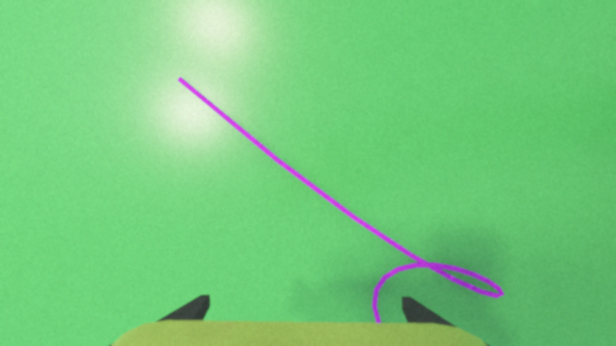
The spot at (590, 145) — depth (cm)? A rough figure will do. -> 24 cm
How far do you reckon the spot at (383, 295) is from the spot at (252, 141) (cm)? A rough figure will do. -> 14 cm
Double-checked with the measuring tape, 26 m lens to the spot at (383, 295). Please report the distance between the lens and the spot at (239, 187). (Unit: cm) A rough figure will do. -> 25 cm
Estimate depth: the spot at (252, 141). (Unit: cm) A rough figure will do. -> 25 cm
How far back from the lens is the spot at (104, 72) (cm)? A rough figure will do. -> 25 cm
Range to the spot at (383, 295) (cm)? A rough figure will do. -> I think there's been a mix-up: it looks like 26 cm, not 26 m.
